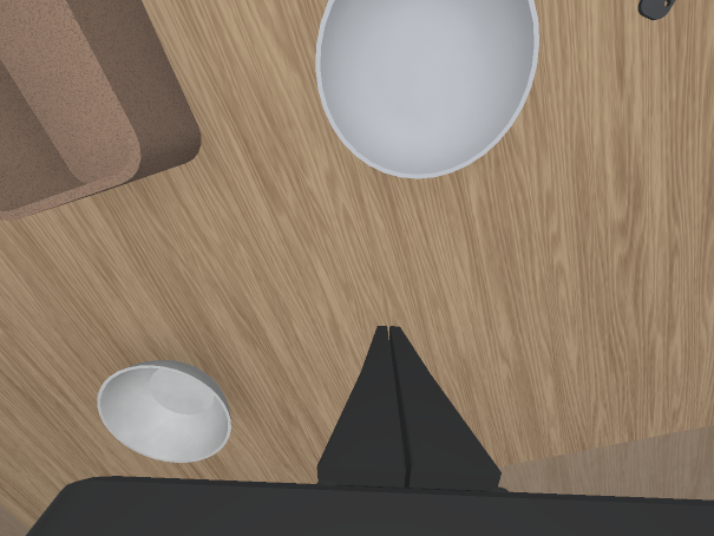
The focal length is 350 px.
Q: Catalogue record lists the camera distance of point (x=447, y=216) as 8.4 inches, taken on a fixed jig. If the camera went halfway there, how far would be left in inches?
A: 4.2 inches
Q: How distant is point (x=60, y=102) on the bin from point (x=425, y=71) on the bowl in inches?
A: 7.7 inches
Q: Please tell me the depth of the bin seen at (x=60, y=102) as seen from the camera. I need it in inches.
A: 7.4 inches
